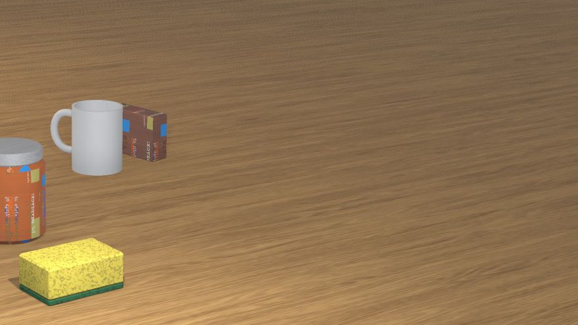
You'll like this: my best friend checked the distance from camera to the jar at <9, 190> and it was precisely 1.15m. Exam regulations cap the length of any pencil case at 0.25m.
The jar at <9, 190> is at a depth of 1.15m.
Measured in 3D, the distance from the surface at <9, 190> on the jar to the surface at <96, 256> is 0.13m.
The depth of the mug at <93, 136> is 1.36m.
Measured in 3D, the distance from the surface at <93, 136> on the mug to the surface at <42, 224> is 0.19m.
